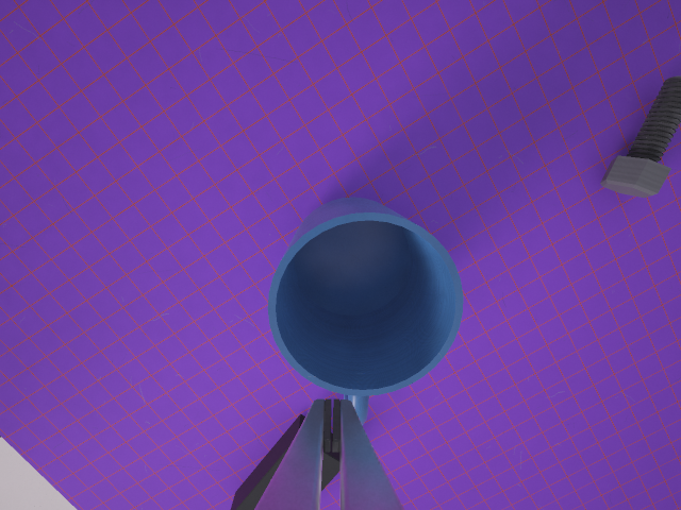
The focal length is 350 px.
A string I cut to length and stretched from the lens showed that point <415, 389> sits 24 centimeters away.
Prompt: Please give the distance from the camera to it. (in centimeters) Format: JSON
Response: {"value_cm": 24}

